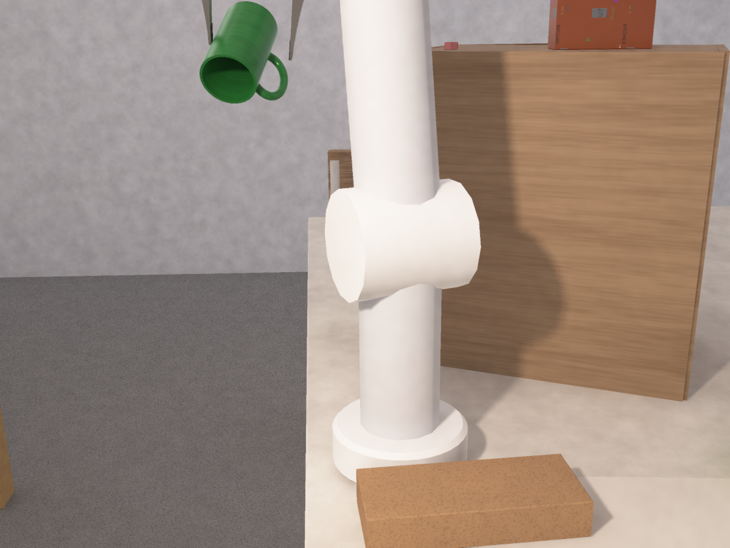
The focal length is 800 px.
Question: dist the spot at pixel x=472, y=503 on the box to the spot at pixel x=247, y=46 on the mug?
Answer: ~58.5 cm

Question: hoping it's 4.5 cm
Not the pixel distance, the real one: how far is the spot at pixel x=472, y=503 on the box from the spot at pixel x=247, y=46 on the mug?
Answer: ~58.5 cm

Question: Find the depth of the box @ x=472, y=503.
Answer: ~54.9 cm

